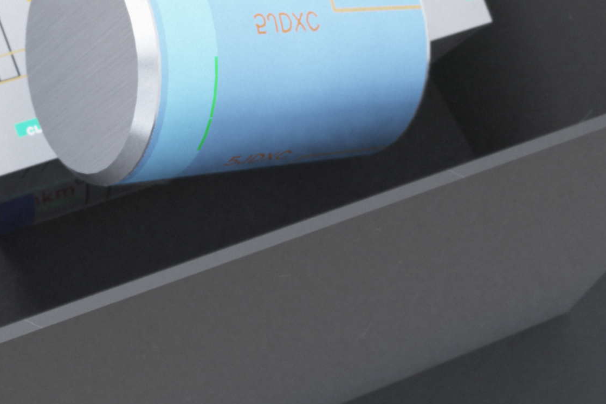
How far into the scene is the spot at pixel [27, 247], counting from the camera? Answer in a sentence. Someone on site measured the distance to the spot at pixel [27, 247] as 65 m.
It looks closer to 65.4 cm, so I'd double-check that 65 m.
